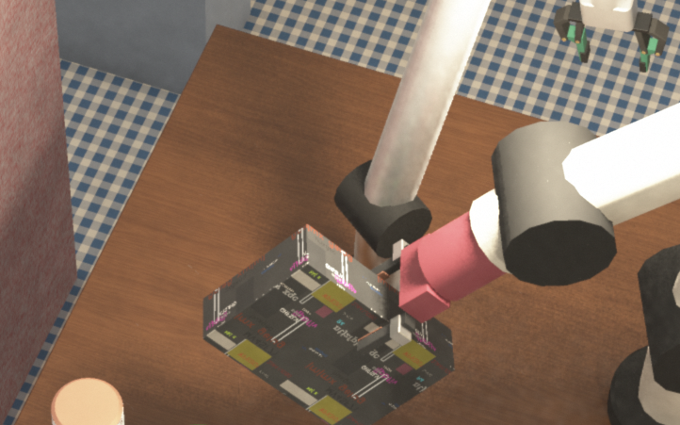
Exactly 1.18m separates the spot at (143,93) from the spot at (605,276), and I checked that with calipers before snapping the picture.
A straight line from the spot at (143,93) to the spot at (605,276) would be 1.18m long.
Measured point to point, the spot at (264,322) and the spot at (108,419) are 0.2m apart.
